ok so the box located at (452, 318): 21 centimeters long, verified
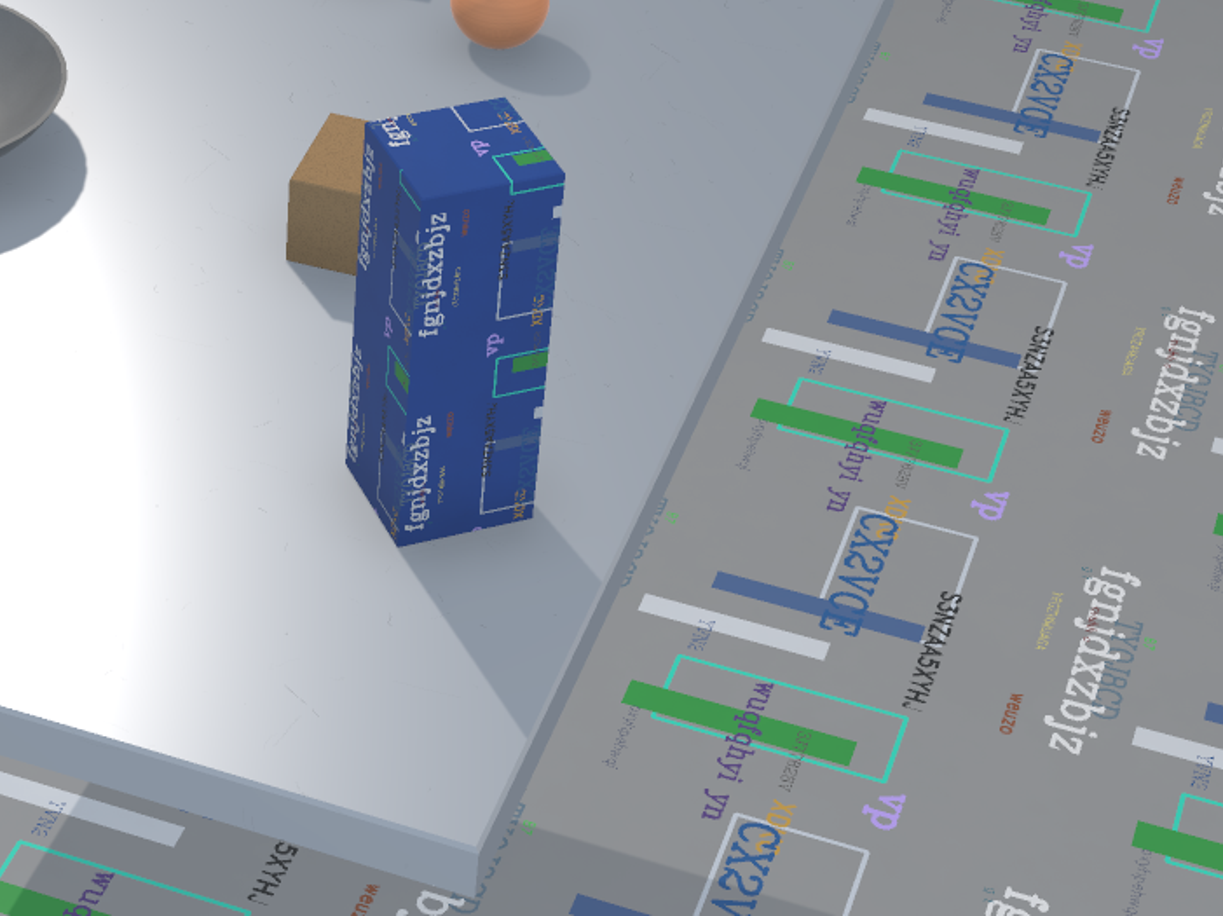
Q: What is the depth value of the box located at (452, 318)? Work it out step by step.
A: Actual size ≈ 21.0 cm (your figure)
Edge pixels: (442, 537), (467, 103)
Size in the image = √((467 − 442)² + (537 − 103)²) = 435 px
Focal length ≈ 3580 px
Depth = focal length × actual size / size in the image = 3580 × 21.0 / 435 = 172.8 cm
